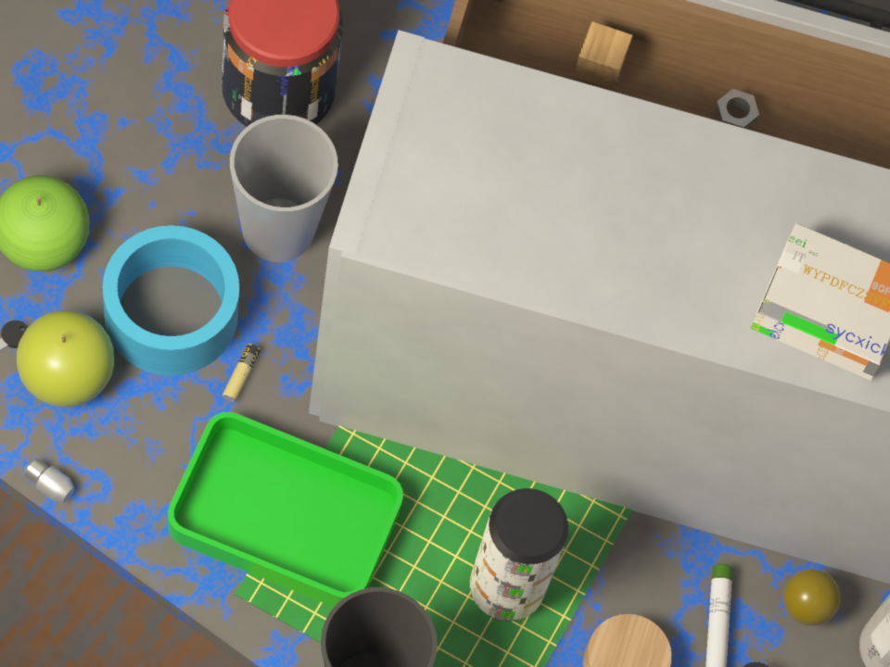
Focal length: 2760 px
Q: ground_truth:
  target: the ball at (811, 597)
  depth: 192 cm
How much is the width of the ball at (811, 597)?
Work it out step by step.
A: Distance from the camera: about 192.0 cm (your figure)
Endpoints: (783, 597), (839, 597)
Size in the image = 839 - 783 = 56 px
Actual size = distance from the camera * size in the image / focal length = 192.0 * 56 / 2760 = 3.9 cm
